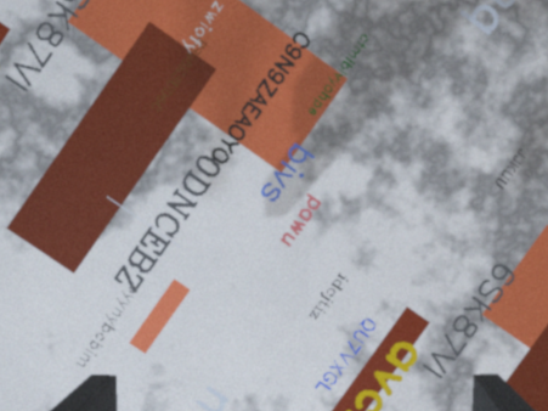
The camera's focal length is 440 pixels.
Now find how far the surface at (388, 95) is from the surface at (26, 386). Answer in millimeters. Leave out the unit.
190

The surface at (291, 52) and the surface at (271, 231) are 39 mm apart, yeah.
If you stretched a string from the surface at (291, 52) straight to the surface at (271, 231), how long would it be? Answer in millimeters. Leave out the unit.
39

